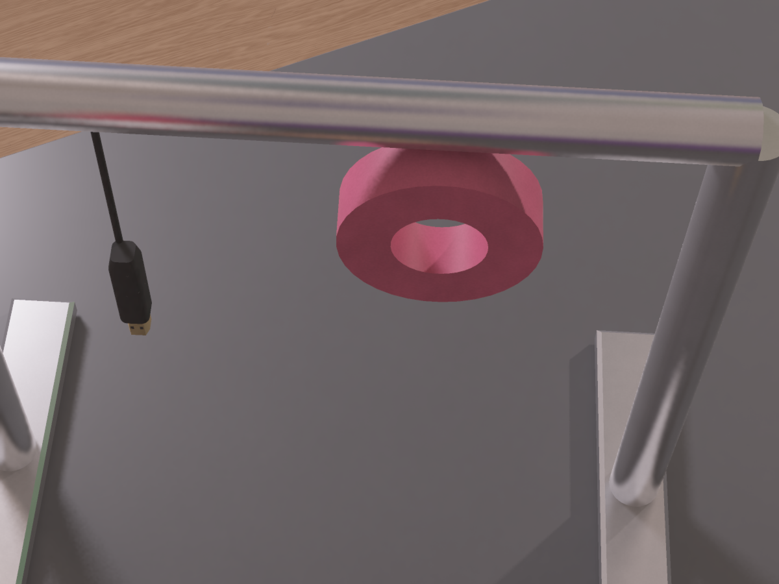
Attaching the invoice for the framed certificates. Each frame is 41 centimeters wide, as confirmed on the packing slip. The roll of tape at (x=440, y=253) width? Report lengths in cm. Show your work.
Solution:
Distance ≈ 50.8 cm
Opposite edges: (337, 220), (542, 231)
Size in the image = √((542 - 337)² + (231 - 220)²) = 205 px
Focal length ≈ 1580 px
True size = distance × size in the image / focal length = 50.8 × 205 / 1580 = 6.6 cm
